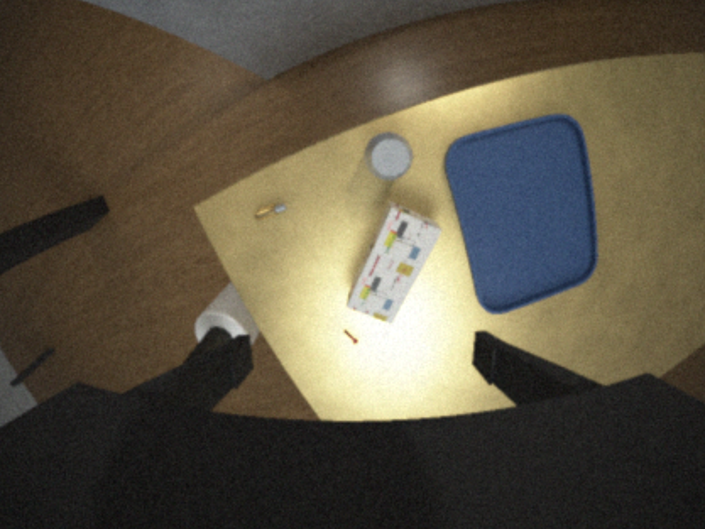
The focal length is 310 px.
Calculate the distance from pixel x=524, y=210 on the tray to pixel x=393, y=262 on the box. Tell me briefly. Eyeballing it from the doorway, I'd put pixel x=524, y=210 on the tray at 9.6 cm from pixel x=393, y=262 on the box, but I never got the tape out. Roughly 17.9 cm.
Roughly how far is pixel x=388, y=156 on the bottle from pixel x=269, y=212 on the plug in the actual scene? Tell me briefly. It's about 17.2 cm.
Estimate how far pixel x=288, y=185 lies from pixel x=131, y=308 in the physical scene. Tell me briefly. About 152.7 cm.
